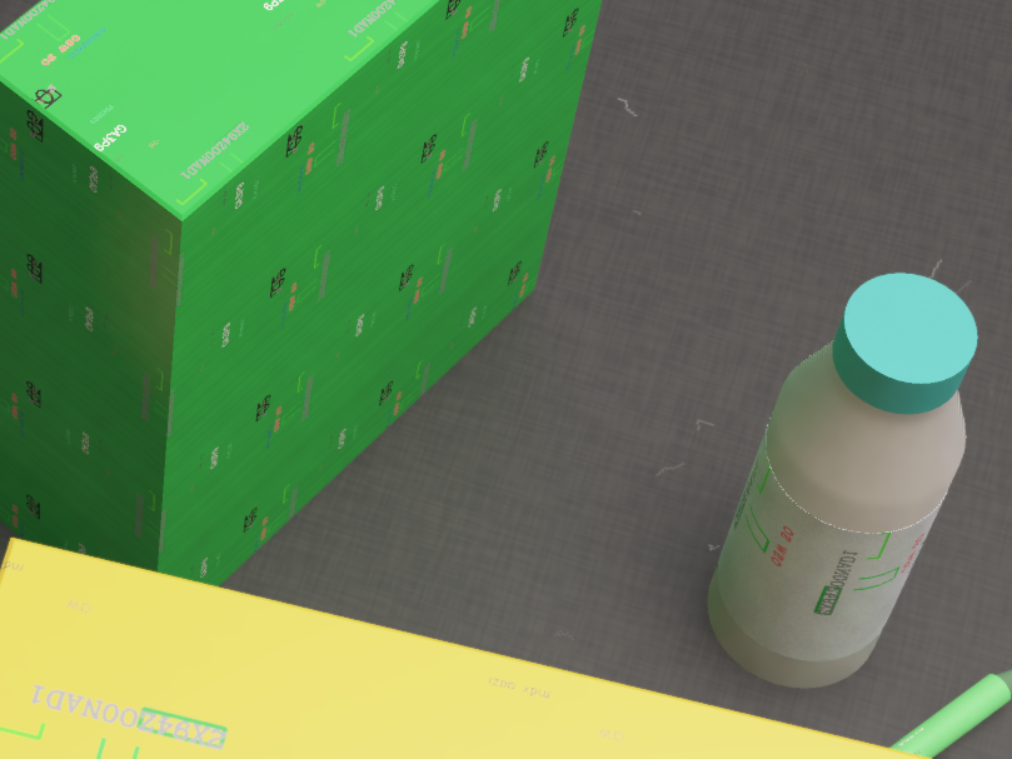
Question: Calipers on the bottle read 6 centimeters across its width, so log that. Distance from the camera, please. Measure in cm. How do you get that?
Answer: Real size = 6.0 cm (your figure)
Edge pixels: (760, 446), (936, 513)
Size in pixels = √((936 − 760)² + (513 − 446)²) = 188 px
Focal length ≈ 3160 px
Depth = focal length × real size ÷ size in pixels = 3160 × 6.0 ÷ 188 = 100.9 cm
